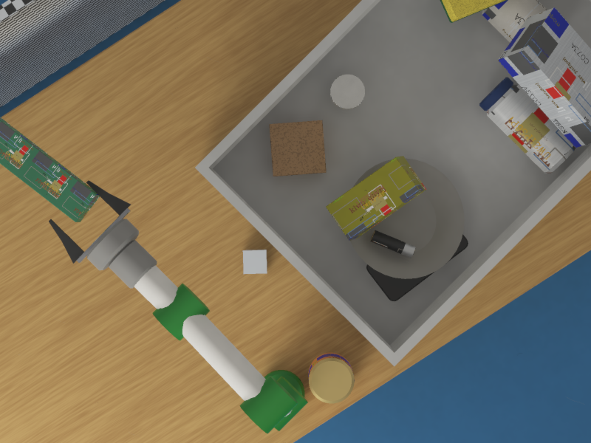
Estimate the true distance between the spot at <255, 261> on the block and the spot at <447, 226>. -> Around 0.9 feet
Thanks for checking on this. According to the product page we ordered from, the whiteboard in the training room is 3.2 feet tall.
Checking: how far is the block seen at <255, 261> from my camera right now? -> Around 11.8 feet
